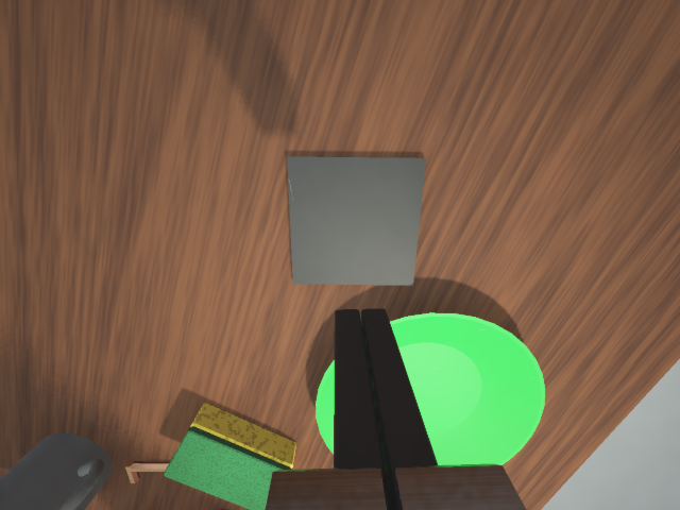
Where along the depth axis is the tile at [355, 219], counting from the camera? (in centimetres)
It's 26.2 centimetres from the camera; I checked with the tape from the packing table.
From what you told me, 26.2 cm.
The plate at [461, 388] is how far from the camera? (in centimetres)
The depth is 32.4 cm.
